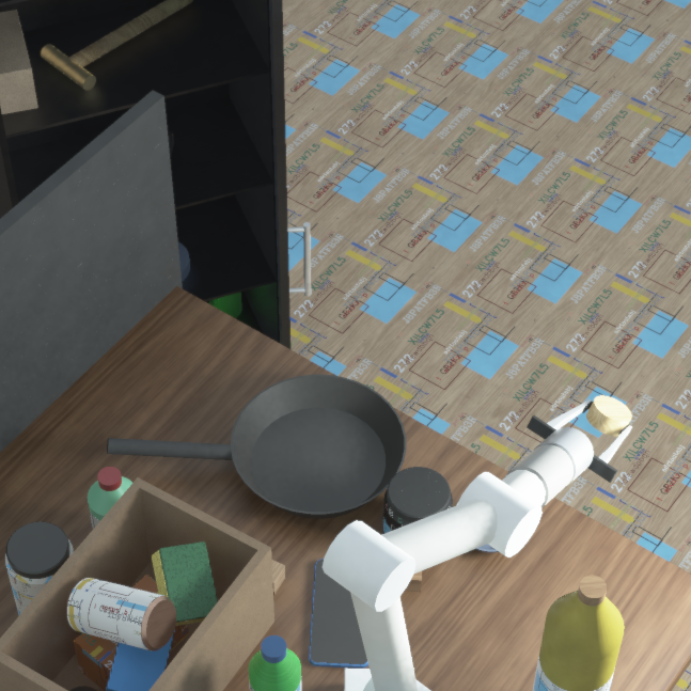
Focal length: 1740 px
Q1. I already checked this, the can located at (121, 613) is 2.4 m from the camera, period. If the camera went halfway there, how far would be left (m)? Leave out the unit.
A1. 1.2

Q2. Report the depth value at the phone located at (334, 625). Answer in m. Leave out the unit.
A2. 2.63

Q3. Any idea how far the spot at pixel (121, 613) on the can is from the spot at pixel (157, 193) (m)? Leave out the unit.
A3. 0.8

